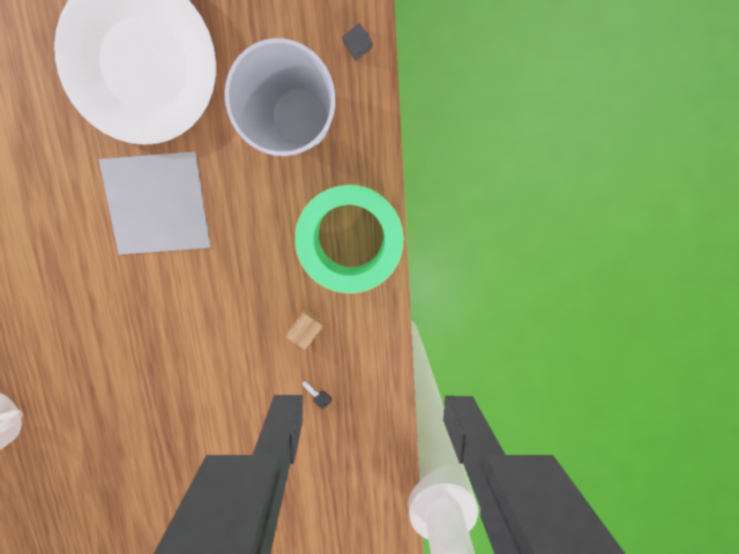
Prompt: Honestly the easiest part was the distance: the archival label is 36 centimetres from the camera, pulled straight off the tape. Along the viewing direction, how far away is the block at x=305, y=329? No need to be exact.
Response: 50 centimetres

